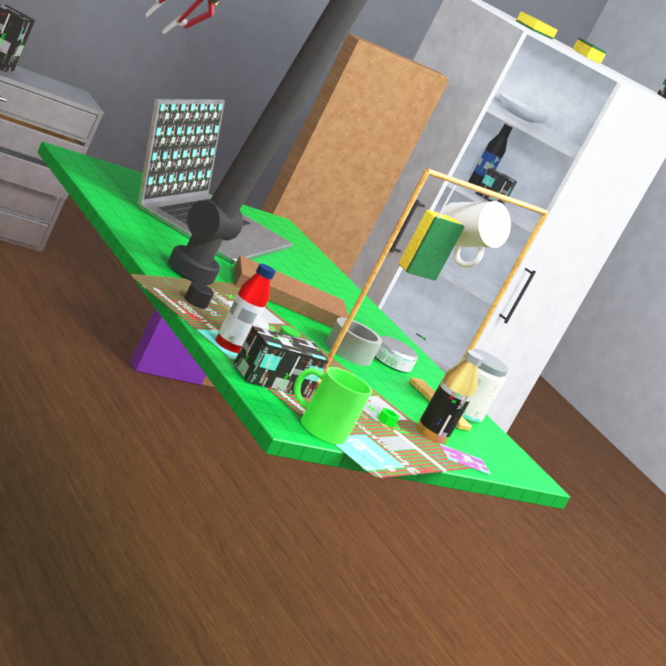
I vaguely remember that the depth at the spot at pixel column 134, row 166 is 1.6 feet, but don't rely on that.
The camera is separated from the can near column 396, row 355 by 8.5 feet.
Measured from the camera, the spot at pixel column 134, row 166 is 18 feet away.
